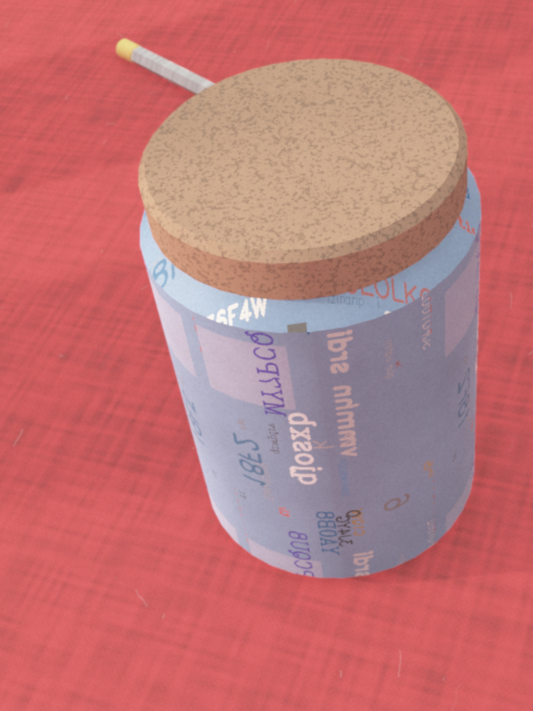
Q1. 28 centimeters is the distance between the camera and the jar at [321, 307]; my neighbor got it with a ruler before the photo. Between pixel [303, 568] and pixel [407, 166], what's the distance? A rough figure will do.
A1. 15 centimeters

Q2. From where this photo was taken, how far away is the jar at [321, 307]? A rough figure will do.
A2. Depth: 28 centimeters.

